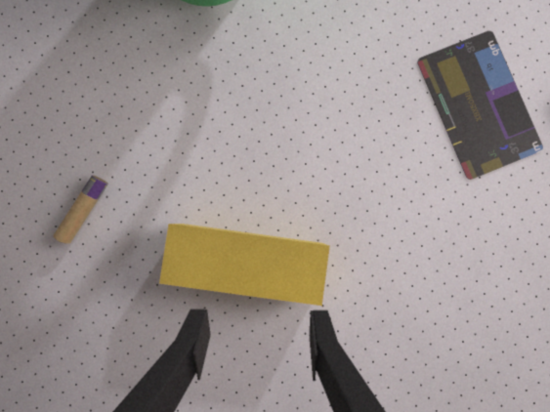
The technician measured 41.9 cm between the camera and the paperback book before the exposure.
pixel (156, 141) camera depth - 22.1 cm
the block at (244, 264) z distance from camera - 18.7 cm
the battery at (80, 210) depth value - 20.8 cm
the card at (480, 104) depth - 22.1 cm
